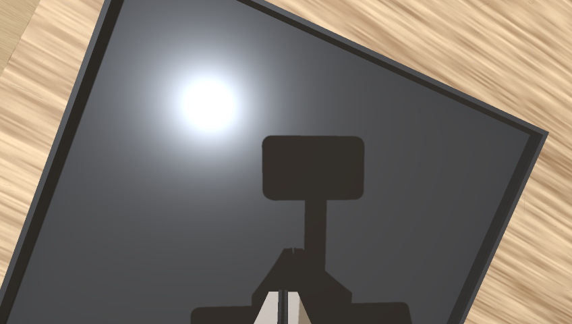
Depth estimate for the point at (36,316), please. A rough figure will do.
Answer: 20 centimeters
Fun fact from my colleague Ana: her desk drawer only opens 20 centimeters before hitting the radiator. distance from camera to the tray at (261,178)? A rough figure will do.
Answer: 21 centimeters
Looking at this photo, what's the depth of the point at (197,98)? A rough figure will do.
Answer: 20 centimeters
